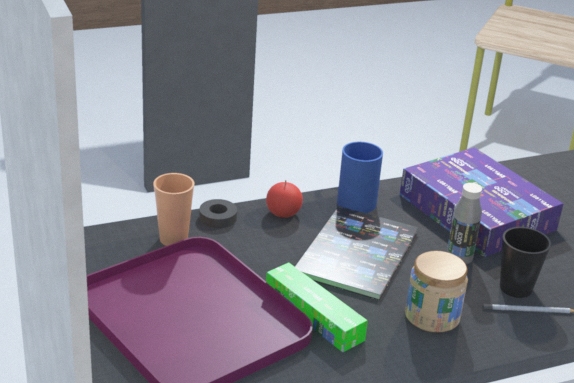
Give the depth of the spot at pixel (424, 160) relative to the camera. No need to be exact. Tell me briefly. It's 12 feet away.
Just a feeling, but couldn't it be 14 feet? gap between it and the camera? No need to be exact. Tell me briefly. Estimated at 12 feet.
